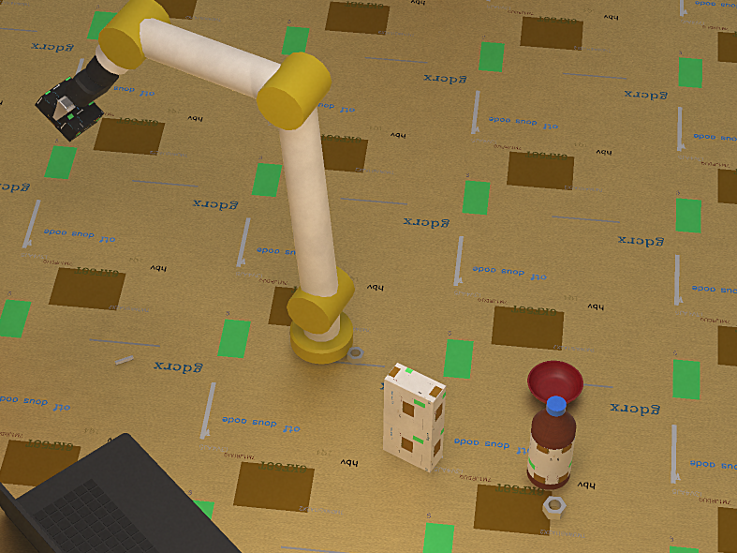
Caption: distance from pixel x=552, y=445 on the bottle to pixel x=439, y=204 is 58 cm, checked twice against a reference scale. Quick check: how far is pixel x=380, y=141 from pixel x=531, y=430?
71 cm.
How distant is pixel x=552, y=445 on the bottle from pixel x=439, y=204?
58 cm.
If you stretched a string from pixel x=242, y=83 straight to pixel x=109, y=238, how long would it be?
56 cm.
